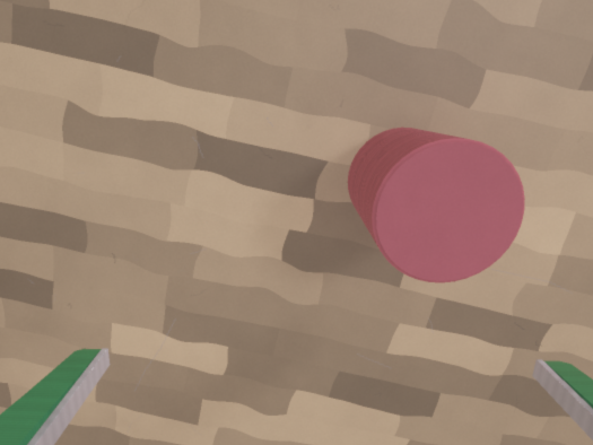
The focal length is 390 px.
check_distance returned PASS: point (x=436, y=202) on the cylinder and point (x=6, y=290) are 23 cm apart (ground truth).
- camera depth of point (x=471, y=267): 14 cm
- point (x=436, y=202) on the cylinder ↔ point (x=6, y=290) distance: 23 cm
